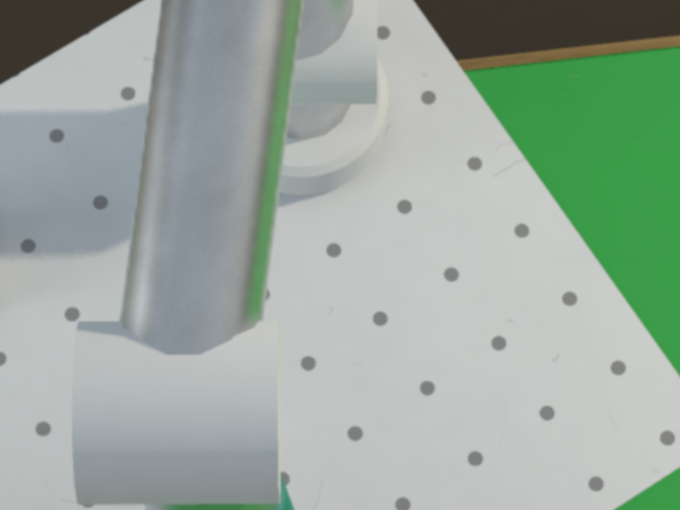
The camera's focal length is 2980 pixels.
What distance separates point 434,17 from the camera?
2.1 metres
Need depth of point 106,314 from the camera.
1.47 metres
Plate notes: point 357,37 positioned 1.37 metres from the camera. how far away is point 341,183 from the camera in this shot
1.49 metres
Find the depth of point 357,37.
1.37 metres
